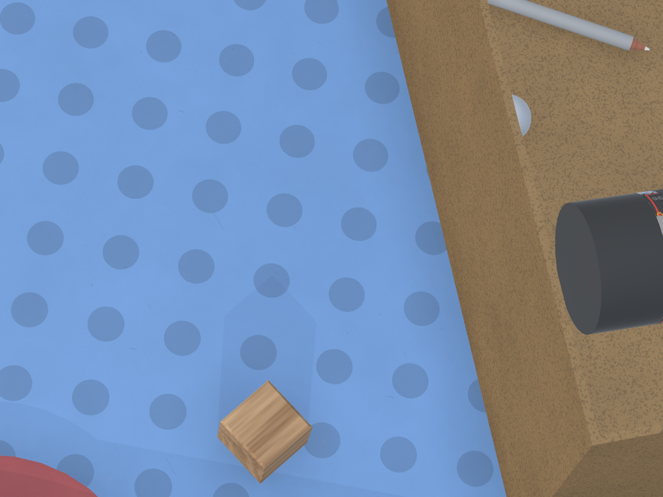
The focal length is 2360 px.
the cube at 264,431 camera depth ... 1.35 metres.
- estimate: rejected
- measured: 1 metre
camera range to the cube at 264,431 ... 1 metre.
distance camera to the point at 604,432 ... 1.04 metres.
